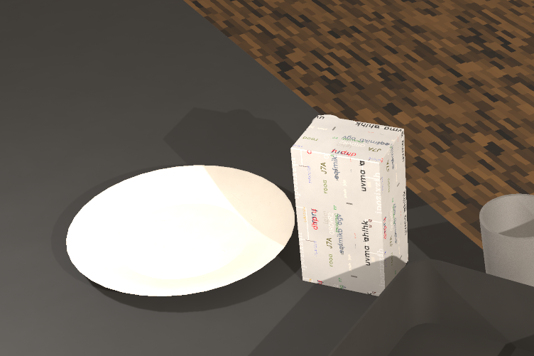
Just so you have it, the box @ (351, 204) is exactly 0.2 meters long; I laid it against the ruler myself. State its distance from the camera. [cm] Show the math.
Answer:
Physical size ≈ 20.0 cm (given)
Endpoints: (346, 119), (352, 290)
Size in the image = sqrt((352 - 346)^2 + (290 - 119)^2) = 171 px
Focal length ≈ 1310 px
Depth = focal length * physical size / size in the image = 1310 * 20.0 / 171 = 153.2 cm
